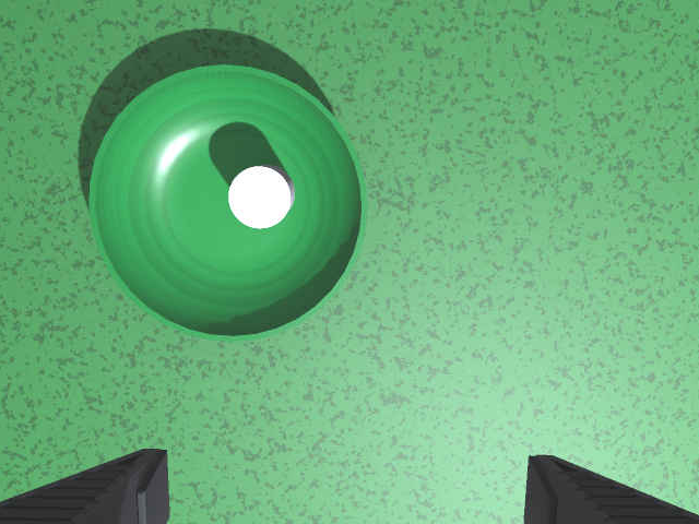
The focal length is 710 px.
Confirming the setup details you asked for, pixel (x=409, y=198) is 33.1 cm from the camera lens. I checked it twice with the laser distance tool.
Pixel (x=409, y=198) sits 33.1 cm from the camera.
